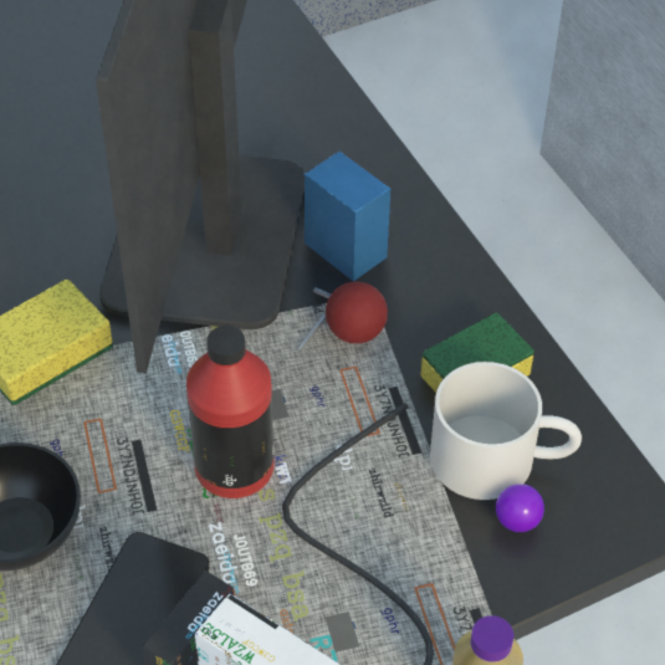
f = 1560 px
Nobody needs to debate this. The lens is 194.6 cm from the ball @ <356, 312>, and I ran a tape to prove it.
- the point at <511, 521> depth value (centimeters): 179.7
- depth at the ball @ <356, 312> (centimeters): 194.6
